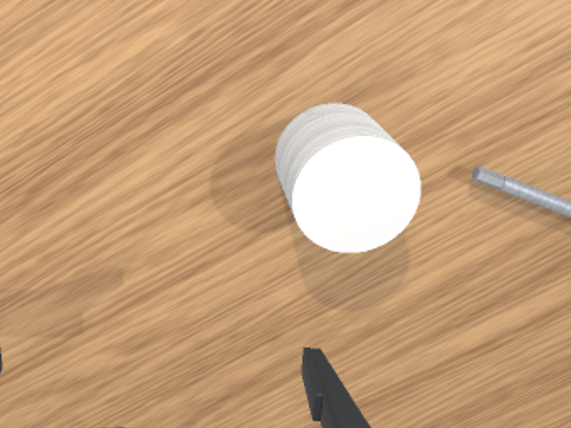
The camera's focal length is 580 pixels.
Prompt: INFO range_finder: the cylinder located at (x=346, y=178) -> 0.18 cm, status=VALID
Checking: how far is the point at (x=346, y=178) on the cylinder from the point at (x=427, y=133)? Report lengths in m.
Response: 0.051 metres

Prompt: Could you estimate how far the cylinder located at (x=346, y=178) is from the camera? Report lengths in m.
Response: Roughly 0.18 metres. The 0.18 cm figure must have the wrong number or unit.

